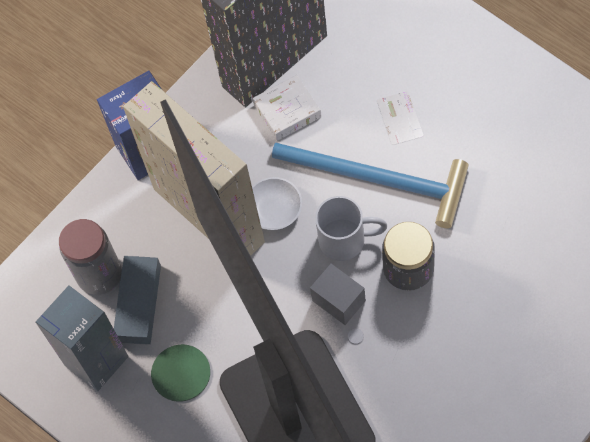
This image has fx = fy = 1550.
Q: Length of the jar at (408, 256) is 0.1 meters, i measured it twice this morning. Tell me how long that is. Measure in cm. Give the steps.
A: Actual size = 10.0 cm (your figure)
So the length is 10.0 cm.
